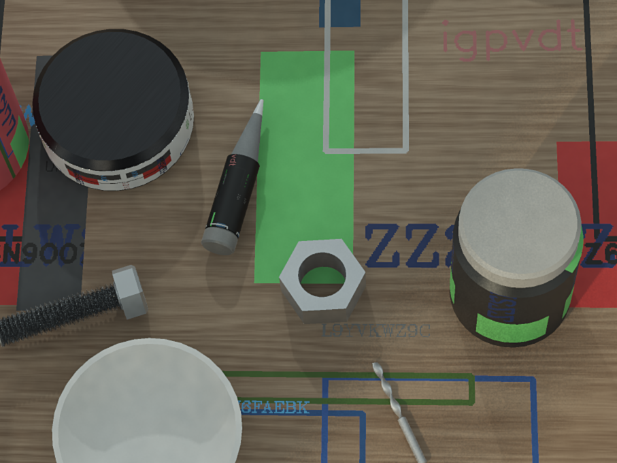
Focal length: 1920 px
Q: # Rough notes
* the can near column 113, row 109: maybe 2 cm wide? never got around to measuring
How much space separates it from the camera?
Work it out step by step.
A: True size ≈ 8.4 cm
Edges: (38, 133), (188, 86)
Size in the image = √((188 - 38)² + (133 - 86)²) = 157 px
Depth = focal length · true size / size in the image = 1920 · 8.4 / 157 = 102.7 cm
